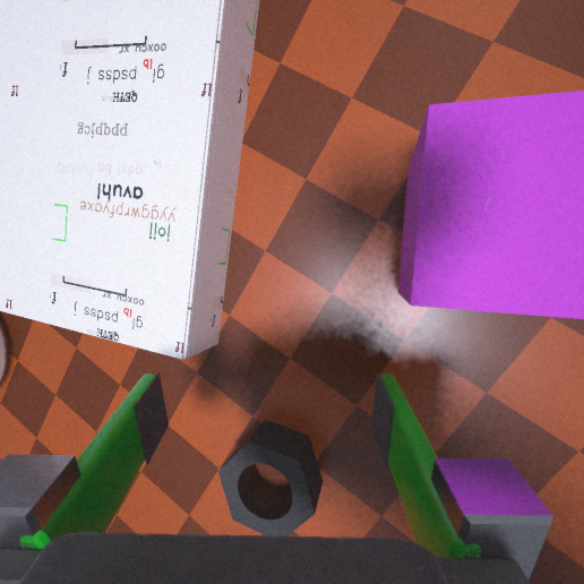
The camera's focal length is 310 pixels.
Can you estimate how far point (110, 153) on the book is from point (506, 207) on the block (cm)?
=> 14.1
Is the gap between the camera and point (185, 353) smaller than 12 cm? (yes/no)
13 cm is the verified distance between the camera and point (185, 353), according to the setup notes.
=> No
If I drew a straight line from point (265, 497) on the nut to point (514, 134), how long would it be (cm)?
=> 16.7
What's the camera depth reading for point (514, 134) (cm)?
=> 7.6
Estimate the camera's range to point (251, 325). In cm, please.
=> 15.2
